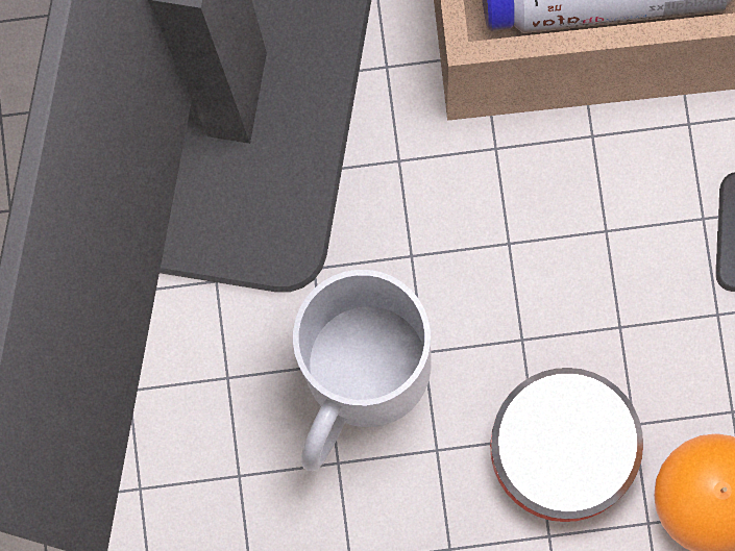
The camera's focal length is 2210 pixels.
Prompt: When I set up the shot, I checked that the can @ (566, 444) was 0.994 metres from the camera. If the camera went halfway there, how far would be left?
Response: 0.497 metres.

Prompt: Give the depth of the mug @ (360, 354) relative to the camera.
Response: 1.029 metres.

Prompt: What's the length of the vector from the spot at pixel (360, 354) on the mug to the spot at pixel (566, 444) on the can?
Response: 0.107 metres.

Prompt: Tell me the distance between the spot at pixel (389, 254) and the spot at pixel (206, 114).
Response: 0.112 metres.

